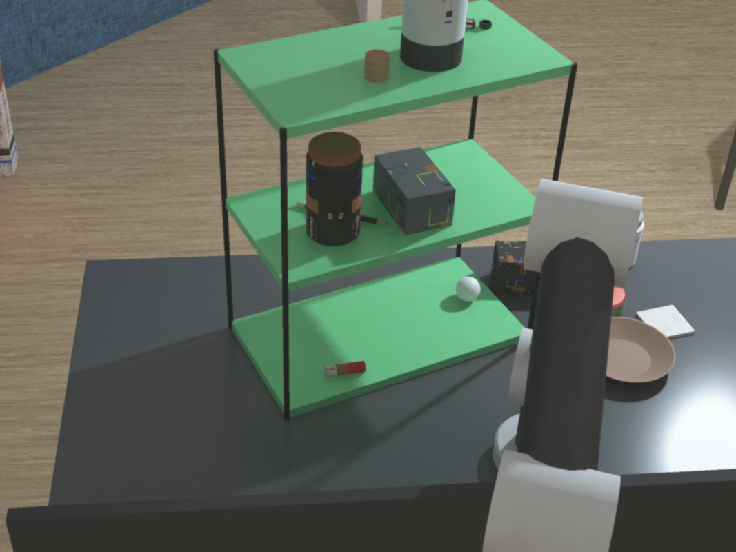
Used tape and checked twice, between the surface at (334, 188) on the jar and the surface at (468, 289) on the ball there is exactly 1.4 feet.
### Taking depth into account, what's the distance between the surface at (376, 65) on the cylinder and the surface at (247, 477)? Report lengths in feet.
2

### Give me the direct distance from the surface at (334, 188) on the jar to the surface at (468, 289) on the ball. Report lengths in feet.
1.4

